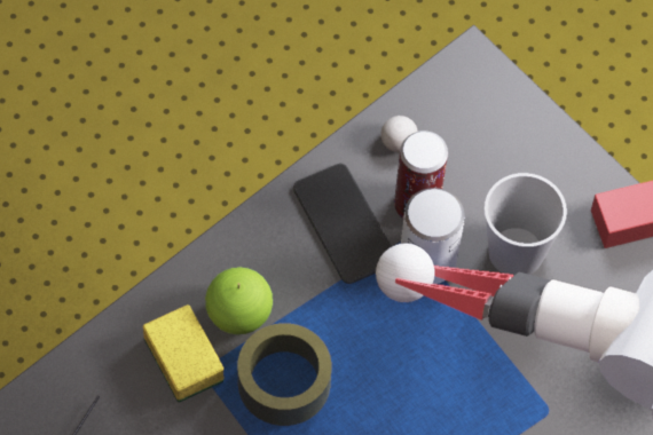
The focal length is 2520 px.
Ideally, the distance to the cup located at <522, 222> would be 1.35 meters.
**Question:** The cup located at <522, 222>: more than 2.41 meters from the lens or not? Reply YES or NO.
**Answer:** YES

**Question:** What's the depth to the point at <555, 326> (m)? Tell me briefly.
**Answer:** 2.57 meters from the camera.

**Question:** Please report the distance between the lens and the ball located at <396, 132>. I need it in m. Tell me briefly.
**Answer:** Approximately 2.91 meters.

